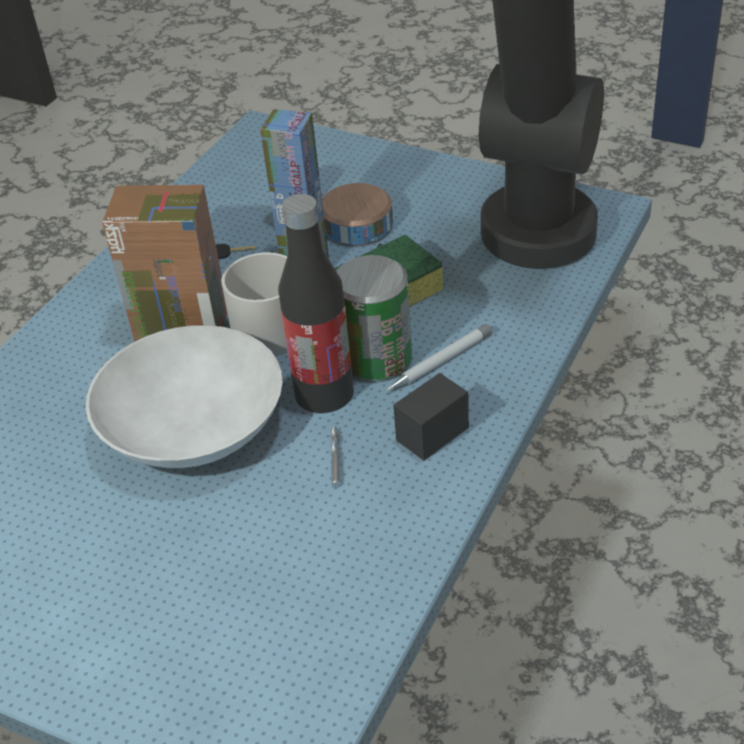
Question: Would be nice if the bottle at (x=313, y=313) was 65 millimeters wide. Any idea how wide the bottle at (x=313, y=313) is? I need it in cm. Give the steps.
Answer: Distance from the camera ≈ 111.0 cm
Opposite edges: (280, 307), (343, 299)
Size in pixels = √((343 - 280)² + (307 - 299)²) = 64 px
Focal length ≈ 1200 px
Actual size = distance from the camera · size in pixels / focal length = 111.0 · 64 / 1200 = 5.9 cm
